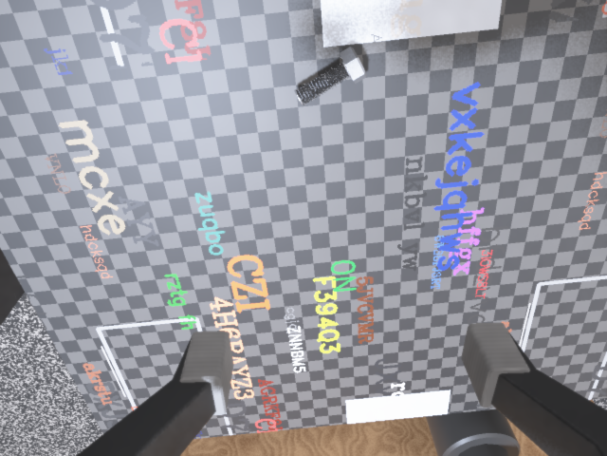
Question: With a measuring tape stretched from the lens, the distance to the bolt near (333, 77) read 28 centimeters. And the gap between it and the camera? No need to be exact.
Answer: 28 centimeters

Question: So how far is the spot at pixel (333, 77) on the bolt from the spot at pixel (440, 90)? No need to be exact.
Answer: 8 centimeters

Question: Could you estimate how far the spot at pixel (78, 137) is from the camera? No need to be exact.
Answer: 31 centimeters

